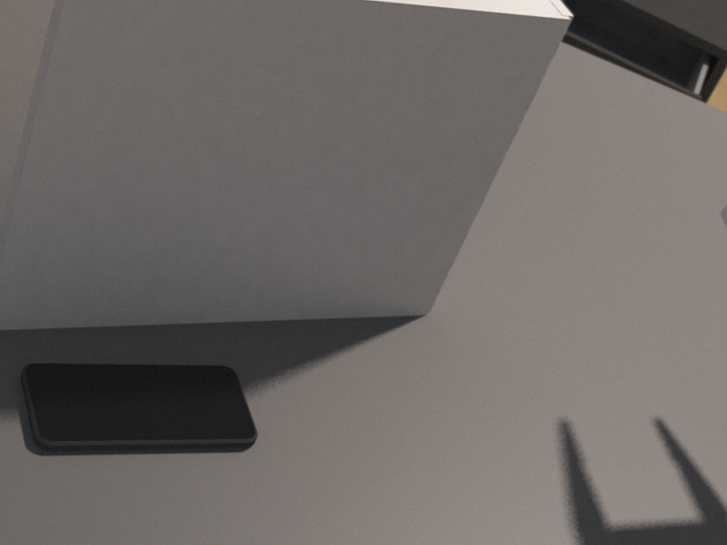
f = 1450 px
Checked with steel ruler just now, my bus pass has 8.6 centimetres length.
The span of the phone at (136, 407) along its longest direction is 14.5 centimetres.
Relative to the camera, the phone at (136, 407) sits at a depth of 91.6 centimetres.
